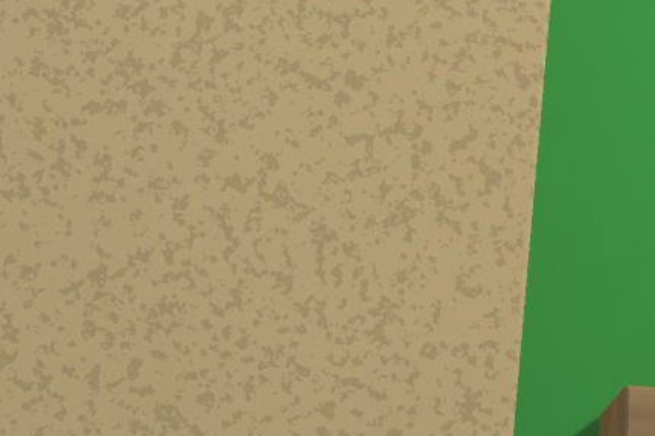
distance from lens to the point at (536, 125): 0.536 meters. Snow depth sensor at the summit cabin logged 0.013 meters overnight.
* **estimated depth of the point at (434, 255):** 0.528 meters.
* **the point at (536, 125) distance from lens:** 0.536 meters.
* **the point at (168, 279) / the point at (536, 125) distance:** 0.088 meters.
